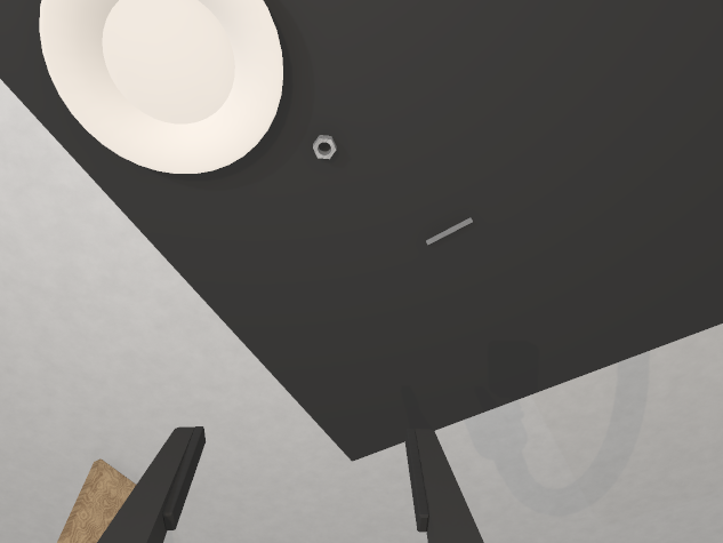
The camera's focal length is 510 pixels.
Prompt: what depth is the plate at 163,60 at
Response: 36.2 centimeters

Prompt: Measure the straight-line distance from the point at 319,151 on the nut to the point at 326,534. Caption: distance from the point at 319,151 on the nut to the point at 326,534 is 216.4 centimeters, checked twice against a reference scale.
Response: 216.4 centimeters

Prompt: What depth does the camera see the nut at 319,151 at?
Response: 38 centimeters

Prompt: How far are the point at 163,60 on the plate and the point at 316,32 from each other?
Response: 10.4 centimeters

